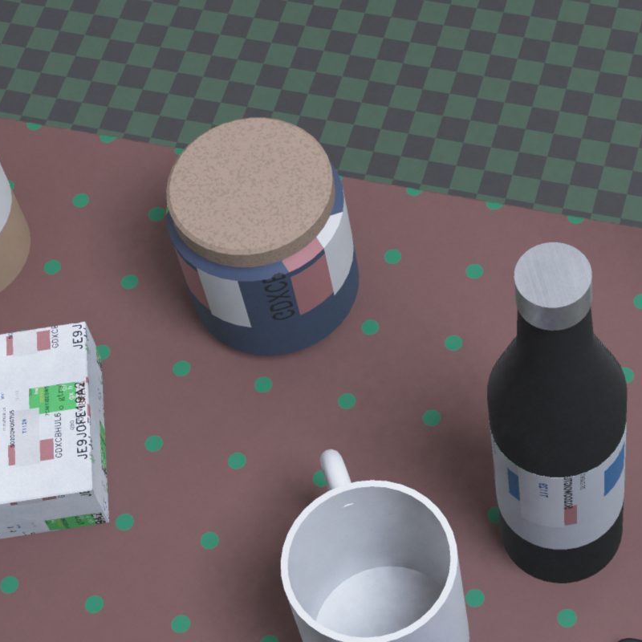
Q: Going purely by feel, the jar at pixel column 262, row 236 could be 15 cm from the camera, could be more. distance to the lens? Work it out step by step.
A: Actual span: about 12.4 cm
Endpoints: (226, 123), (302, 349)
Span in pixels = sqrt((302 - 226)^2 + (349 - 123)^2) = 238 px
Focal length: about 1880 px
Distance = focal length * actual span / span in pixels = 1880 * 12.4 / 238 = 97.9 cm
